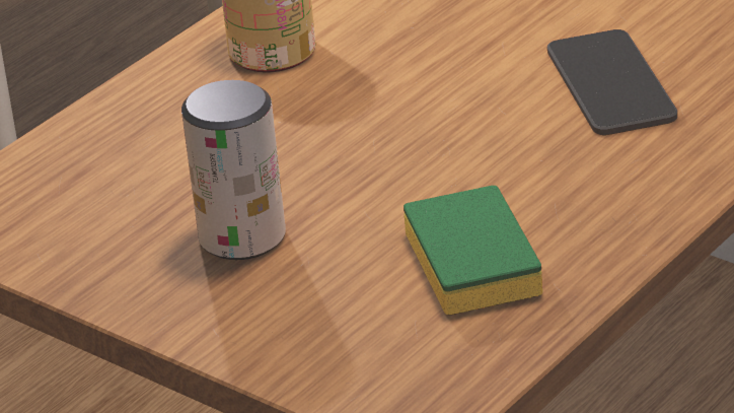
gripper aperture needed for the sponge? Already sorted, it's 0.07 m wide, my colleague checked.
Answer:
0.07 m
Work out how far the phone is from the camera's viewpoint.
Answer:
1.85 m
